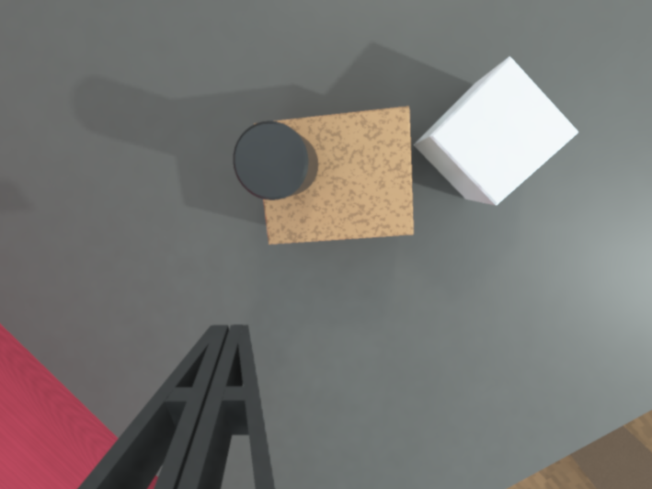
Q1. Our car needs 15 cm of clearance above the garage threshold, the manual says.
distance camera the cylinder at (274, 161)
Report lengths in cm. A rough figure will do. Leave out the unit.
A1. 11

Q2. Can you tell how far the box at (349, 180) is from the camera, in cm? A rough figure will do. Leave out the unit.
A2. 14

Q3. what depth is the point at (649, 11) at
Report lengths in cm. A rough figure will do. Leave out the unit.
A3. 15

